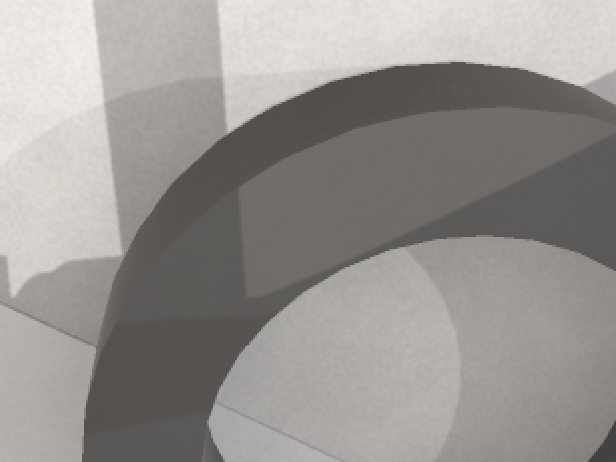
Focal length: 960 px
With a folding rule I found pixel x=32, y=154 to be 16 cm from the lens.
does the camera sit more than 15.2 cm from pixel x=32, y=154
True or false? True.
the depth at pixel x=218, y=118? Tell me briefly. 16.1 cm from the camera.
